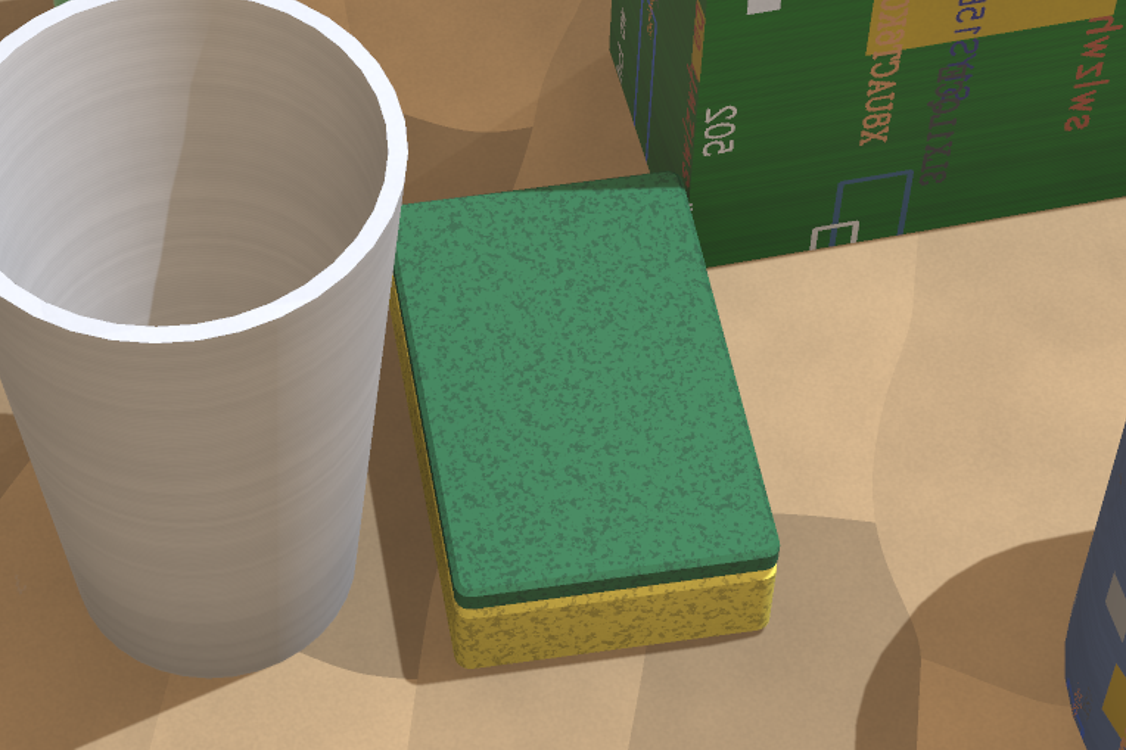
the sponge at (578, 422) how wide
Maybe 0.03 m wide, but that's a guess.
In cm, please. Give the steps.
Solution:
Depth: about 54.8 cm
Opposite edges: (417, 447), (737, 388)
Apparent size = sqrt((737 - 417)^2 + (447 - 388)^2) = 325 px
Focal length: about 3120 px
Actual size = depth * apparent size / focal length = 54.8 * 325 / 3120 = 5.7 cm
